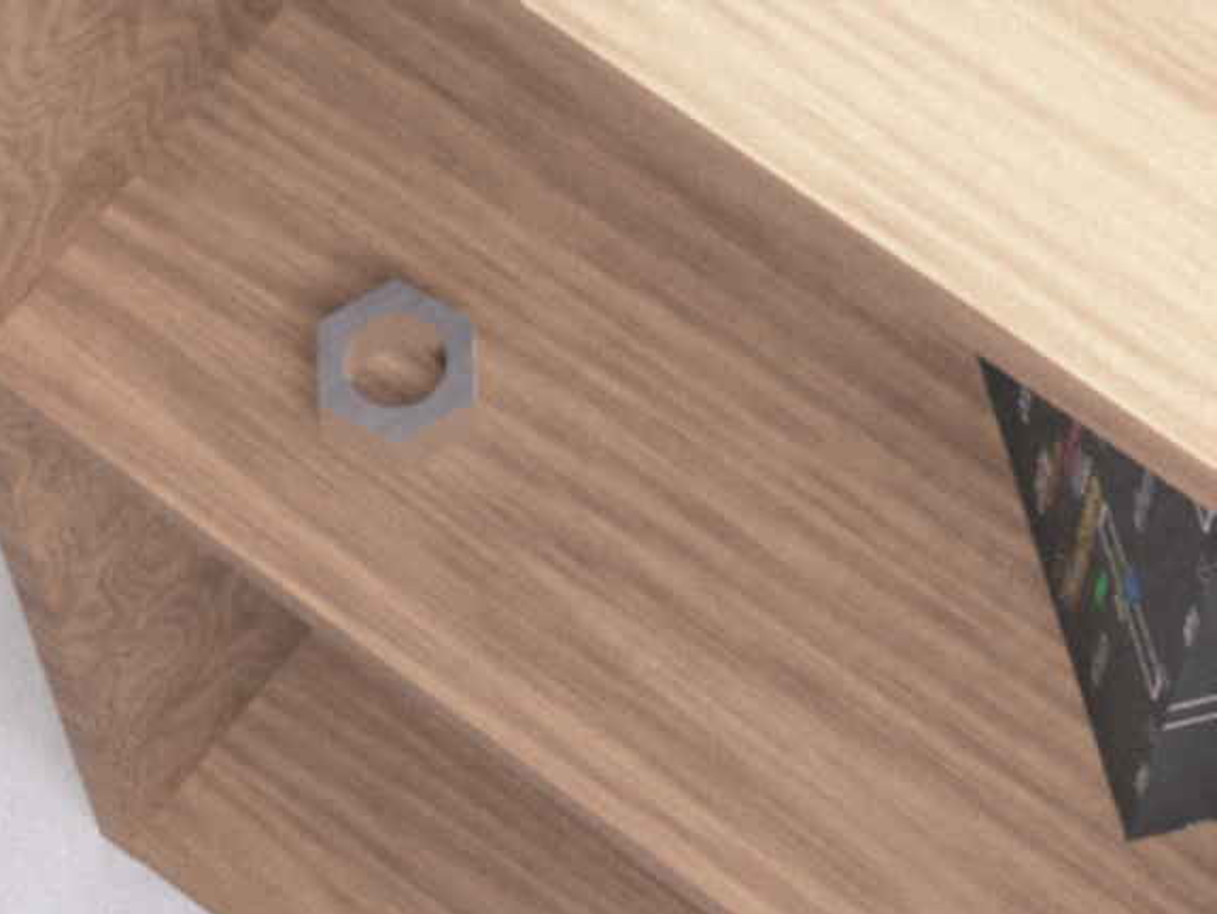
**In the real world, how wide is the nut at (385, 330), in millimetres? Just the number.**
25

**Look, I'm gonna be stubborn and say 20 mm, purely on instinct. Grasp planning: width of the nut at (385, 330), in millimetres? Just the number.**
25

